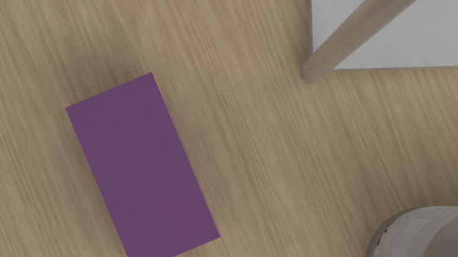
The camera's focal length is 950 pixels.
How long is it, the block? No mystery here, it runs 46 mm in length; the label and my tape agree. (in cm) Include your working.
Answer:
True span ≈ 4.6 cm (from the question)
Answer: 4.6 cm
